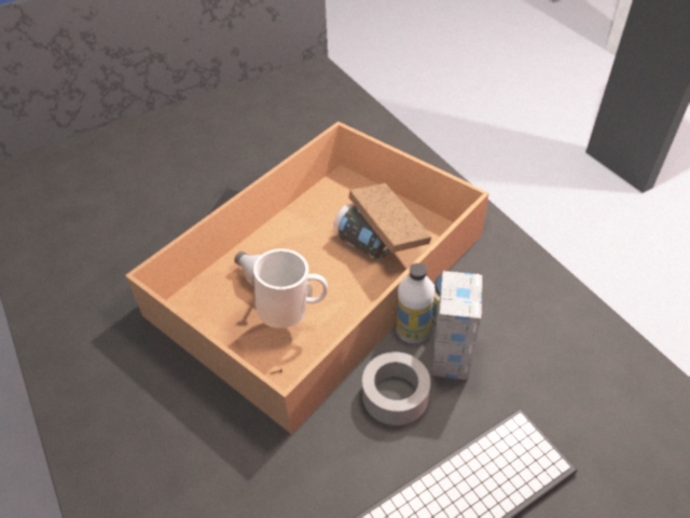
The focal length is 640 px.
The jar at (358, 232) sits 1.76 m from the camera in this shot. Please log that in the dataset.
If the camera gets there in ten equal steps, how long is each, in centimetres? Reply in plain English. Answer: It works out to 17.6 cm.
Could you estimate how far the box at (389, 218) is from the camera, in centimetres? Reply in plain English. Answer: The camera is 172.6 cm from the box at (389, 218).
